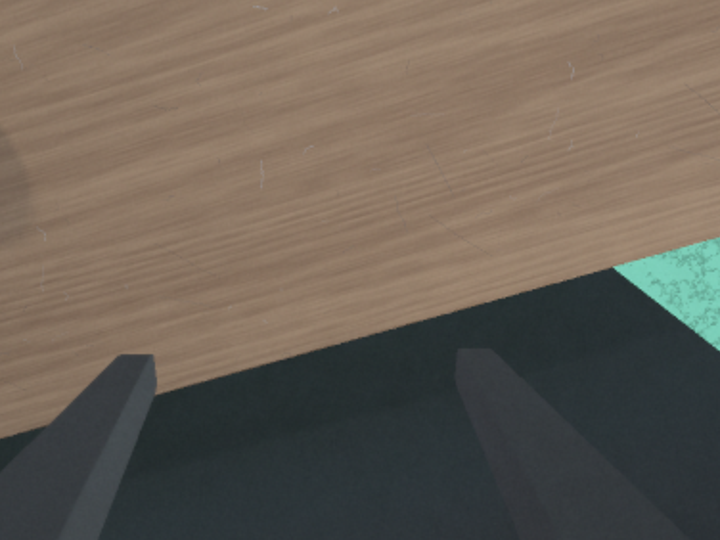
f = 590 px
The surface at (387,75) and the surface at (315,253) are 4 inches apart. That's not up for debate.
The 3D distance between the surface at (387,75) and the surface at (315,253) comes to 4 inches.
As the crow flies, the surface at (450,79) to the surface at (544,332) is 11 inches.
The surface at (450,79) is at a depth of 12 inches.
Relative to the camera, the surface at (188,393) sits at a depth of 23 inches.
